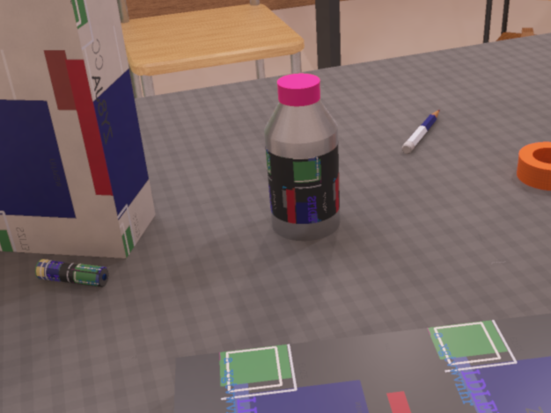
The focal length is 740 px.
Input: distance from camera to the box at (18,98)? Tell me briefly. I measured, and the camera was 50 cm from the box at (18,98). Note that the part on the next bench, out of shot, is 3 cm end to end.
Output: 50 cm.
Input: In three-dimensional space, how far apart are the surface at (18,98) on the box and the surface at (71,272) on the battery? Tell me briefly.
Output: I get 12 cm.
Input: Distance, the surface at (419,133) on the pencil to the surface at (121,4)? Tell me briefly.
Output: It comes to 158 cm.
